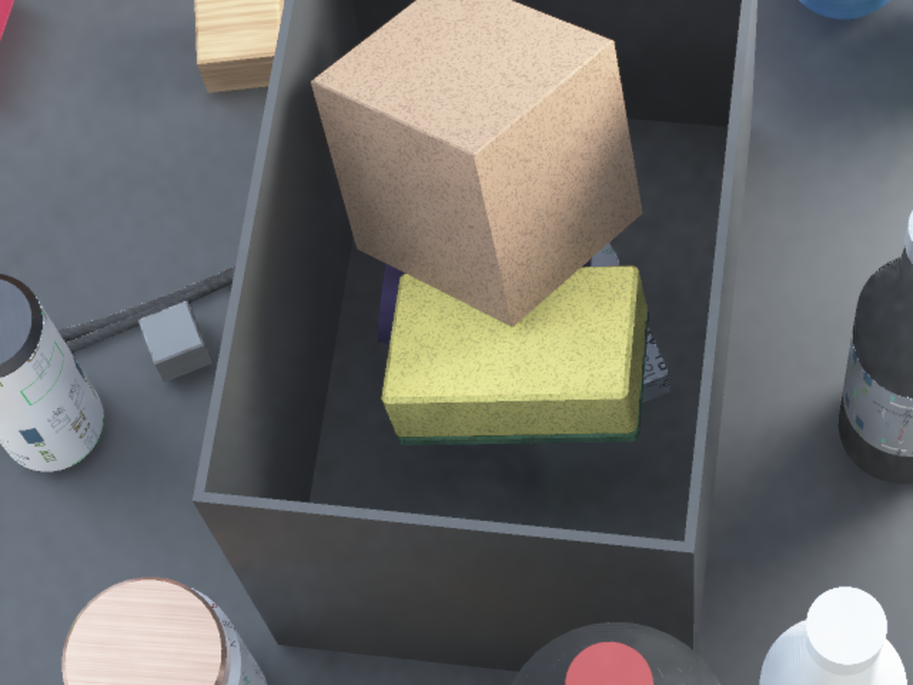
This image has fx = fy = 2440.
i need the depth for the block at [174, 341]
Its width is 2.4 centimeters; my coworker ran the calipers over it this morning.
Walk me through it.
Real size = 2.4 cm (as stated)
Opposite edges: (150, 350), (200, 332)
Apparent size = sqrt((200 - 150)^2 + (350 - 332)^2) = 53 px
Distance from the camera = focal length * real size / apparent size = 2440 * 2.4 / 53 = 110.5 cm
